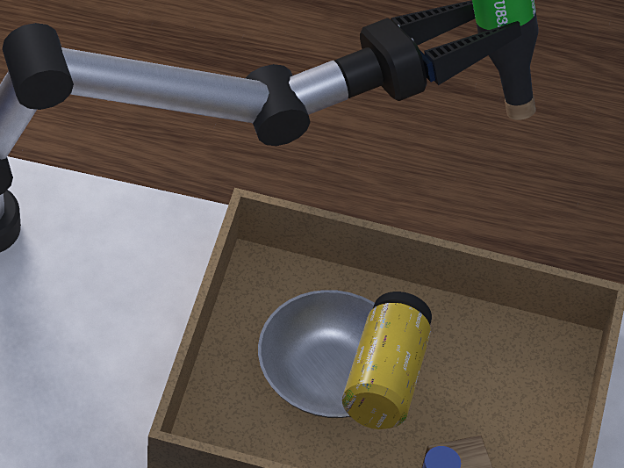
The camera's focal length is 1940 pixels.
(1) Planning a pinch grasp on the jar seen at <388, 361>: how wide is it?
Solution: 0.06 meters
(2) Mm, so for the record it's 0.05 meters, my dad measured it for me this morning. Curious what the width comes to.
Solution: 0.05 meters
